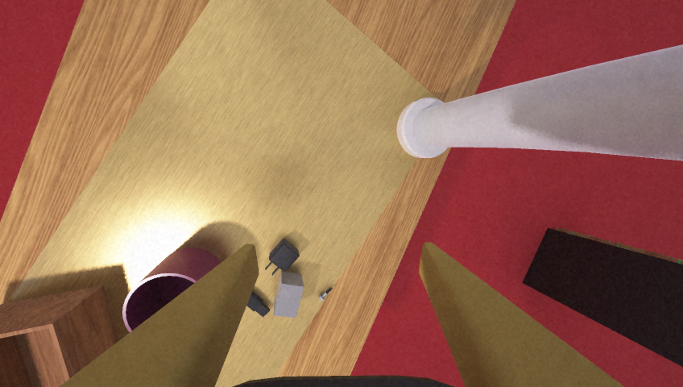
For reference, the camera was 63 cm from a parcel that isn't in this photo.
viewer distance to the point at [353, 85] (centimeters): 40
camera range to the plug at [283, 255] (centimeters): 38
